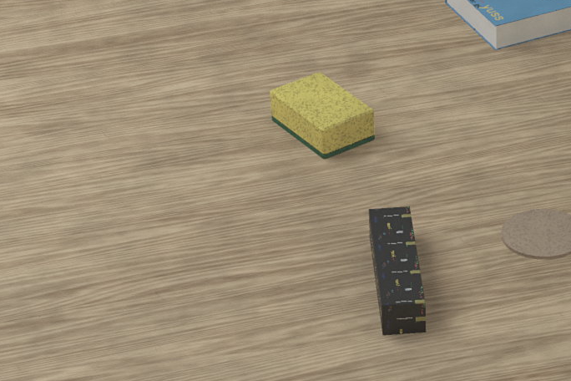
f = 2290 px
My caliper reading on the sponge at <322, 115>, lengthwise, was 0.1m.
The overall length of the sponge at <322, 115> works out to 0.1m.
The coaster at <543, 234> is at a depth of 2.09m.
